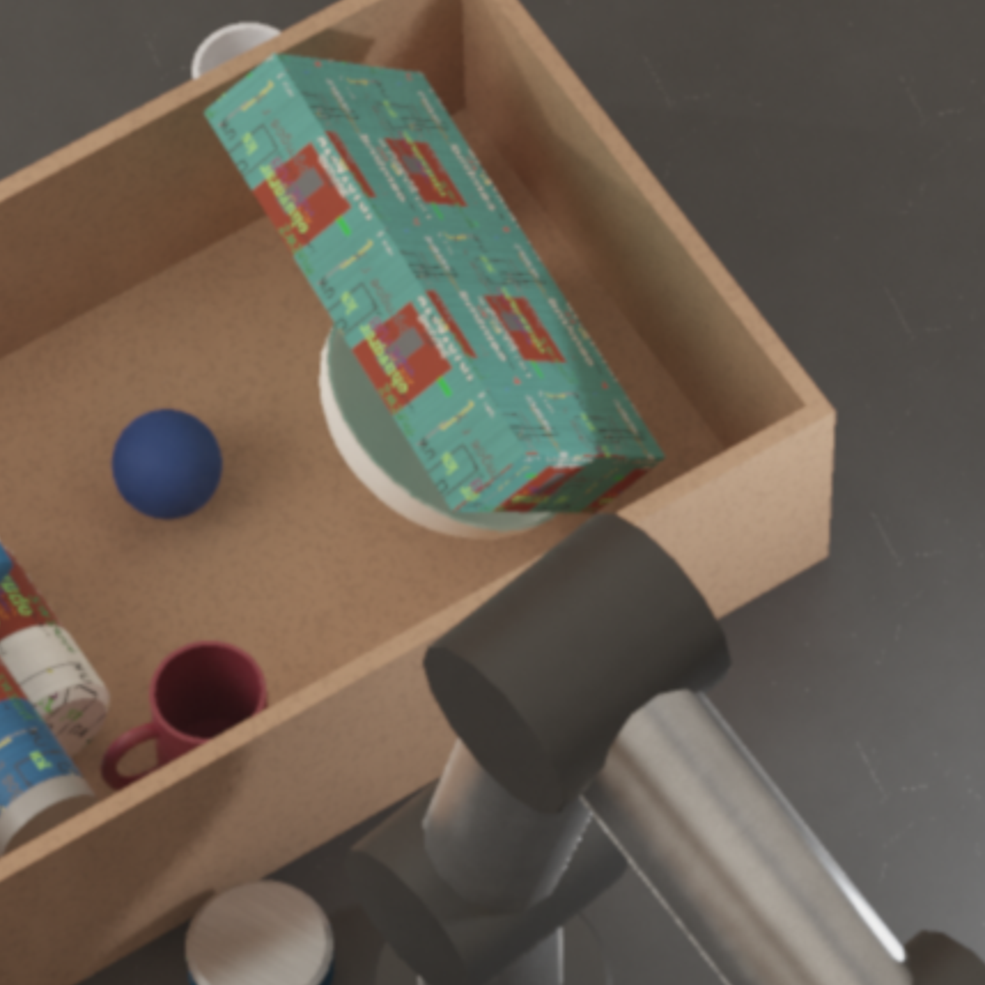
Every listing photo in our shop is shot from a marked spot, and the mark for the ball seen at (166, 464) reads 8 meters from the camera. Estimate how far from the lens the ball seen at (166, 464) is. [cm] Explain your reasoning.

Depth = 800.0 cm (from the question)
No estimate is needed, so the answer is 800.0 cm.
